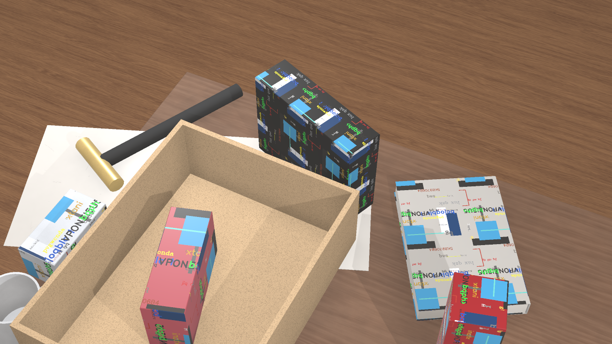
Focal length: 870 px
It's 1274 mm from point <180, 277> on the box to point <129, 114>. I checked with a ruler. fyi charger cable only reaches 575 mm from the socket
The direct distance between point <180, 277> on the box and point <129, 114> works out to 1274 mm.
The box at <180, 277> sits 1170 mm from the camera.
